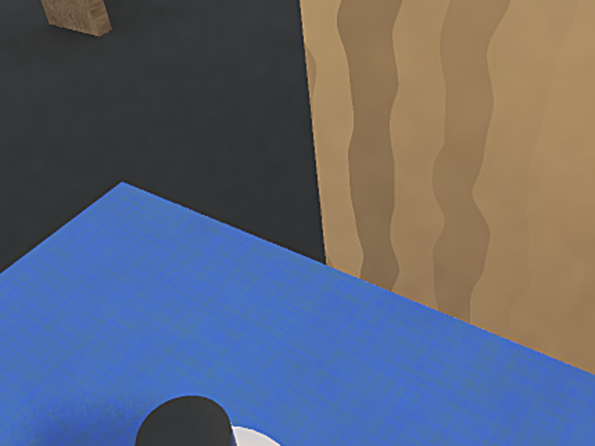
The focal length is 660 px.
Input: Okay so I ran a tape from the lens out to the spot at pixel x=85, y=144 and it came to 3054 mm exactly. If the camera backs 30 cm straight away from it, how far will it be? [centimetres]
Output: That comes to 335.4 cm.
